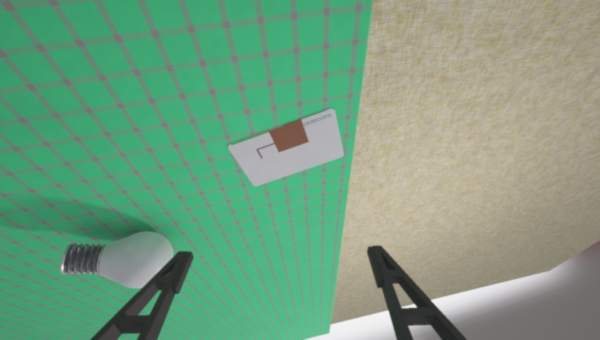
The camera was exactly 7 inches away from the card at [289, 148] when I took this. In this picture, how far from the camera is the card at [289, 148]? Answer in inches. 7 inches
